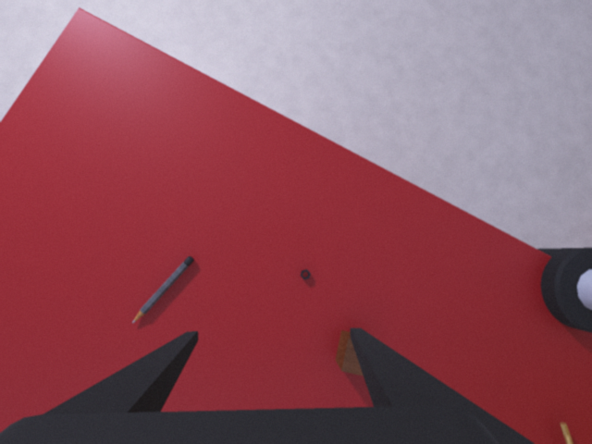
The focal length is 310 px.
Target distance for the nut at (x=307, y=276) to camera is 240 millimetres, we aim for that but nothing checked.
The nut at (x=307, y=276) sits 327 millimetres from the camera.
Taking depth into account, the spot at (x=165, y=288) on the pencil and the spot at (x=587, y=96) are 1809 millimetres apart.
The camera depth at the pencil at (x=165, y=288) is 310 millimetres.
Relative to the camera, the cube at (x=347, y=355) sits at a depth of 291 millimetres.
